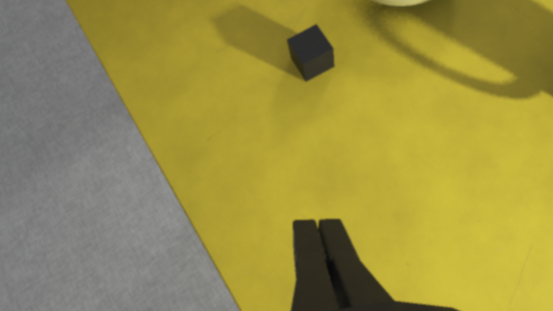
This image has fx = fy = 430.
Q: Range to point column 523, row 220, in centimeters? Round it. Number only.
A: 35
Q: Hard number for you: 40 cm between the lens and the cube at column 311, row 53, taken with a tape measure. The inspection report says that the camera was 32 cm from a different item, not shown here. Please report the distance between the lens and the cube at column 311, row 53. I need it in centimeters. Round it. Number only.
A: 40
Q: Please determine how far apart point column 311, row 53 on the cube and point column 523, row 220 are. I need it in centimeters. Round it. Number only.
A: 23
